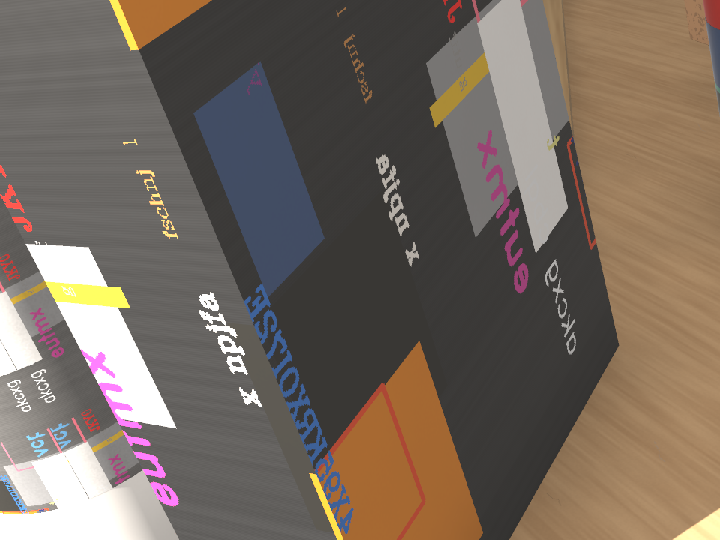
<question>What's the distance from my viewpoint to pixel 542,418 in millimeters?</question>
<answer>357 millimeters</answer>
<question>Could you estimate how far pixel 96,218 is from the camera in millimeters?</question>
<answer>245 millimeters</answer>
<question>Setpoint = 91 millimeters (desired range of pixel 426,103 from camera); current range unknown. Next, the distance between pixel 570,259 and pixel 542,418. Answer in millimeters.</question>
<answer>53 millimeters</answer>
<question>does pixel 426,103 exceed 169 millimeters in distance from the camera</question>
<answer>yes</answer>
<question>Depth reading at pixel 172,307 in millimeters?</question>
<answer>250 millimeters</answer>
